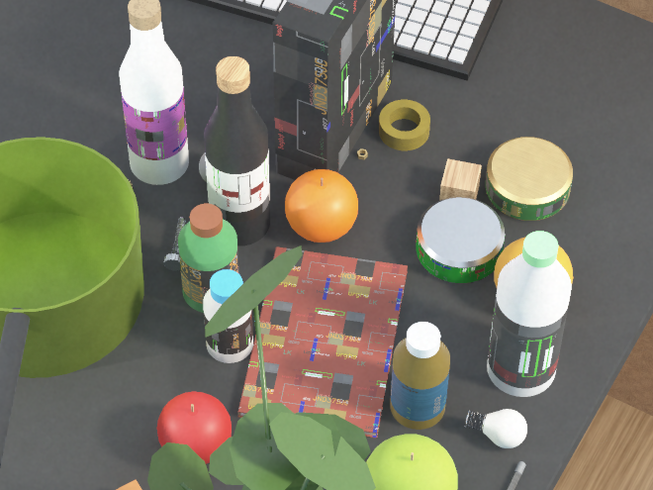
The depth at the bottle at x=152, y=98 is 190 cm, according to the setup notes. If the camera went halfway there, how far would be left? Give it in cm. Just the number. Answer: 95
